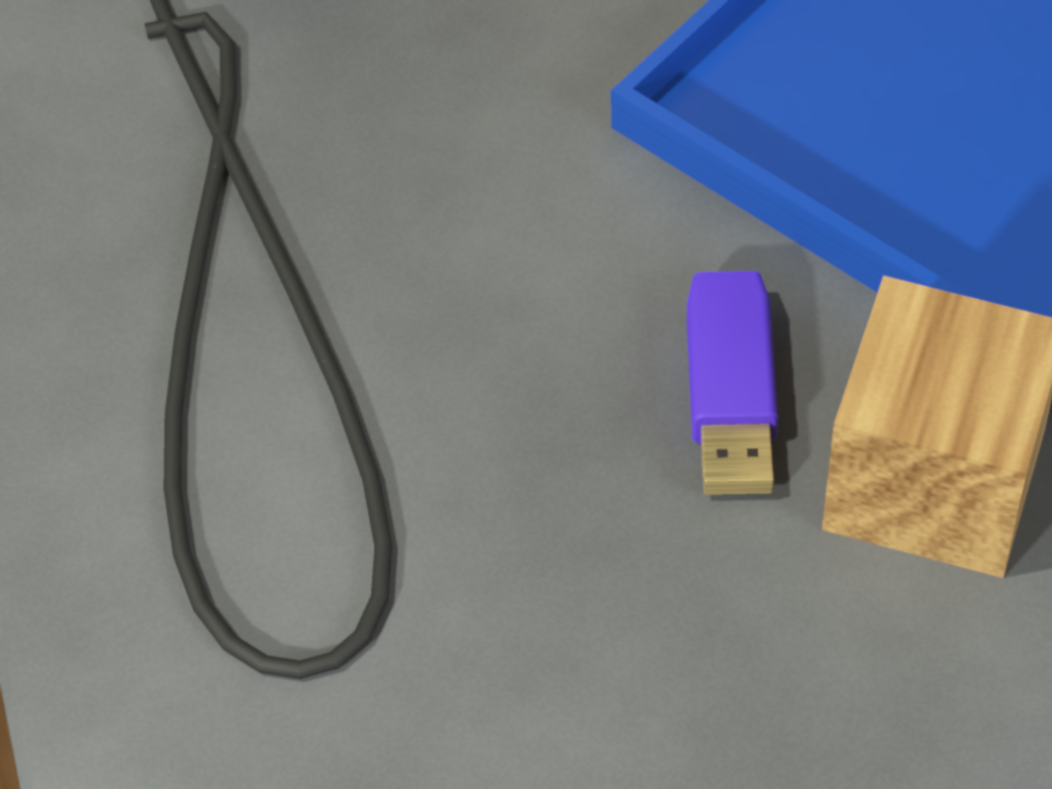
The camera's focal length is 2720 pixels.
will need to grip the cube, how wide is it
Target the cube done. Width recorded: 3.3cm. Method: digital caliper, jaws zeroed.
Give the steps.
Physical span = 3.3 cm (given)
So the width is 3.3 cm.
